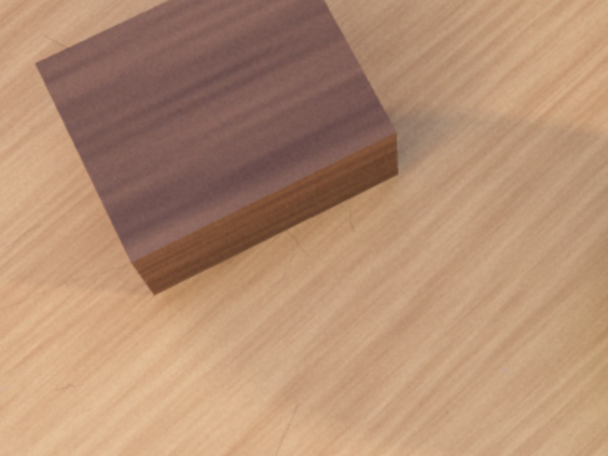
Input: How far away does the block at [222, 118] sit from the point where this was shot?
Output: Maybe 315 mm.
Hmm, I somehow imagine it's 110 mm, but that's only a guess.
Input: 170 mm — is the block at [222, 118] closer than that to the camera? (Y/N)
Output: N.
